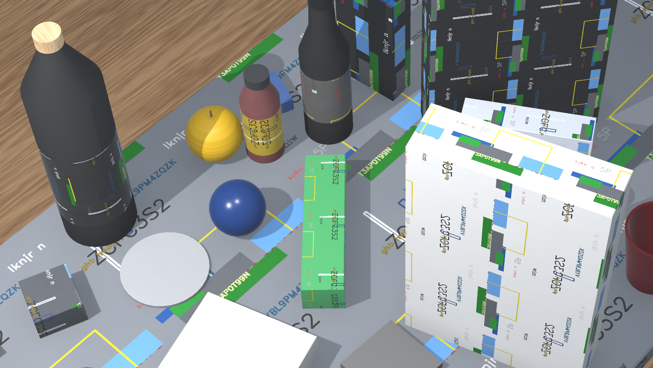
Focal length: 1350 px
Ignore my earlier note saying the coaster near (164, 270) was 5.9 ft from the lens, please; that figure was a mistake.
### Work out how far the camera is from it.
5.1 ft

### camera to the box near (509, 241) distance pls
4.2 ft

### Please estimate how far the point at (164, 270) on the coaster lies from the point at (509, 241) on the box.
1.5 ft

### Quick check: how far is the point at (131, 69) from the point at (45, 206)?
1.2 ft

